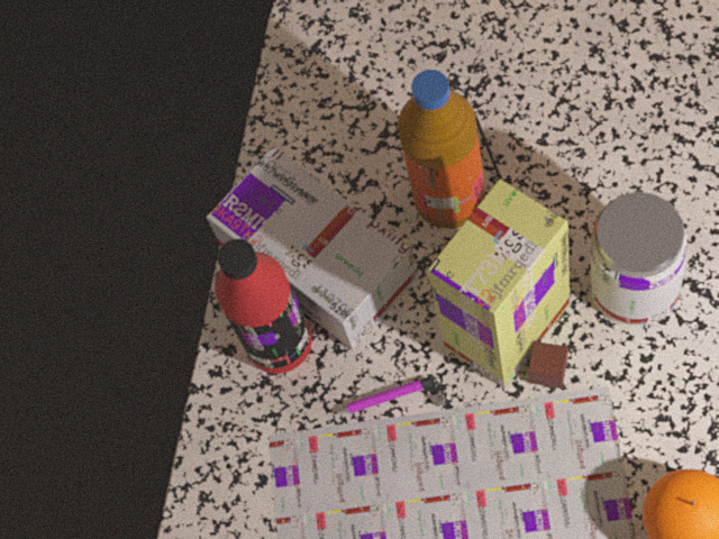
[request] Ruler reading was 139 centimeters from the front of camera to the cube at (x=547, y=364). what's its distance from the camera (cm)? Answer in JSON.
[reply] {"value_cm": 139}
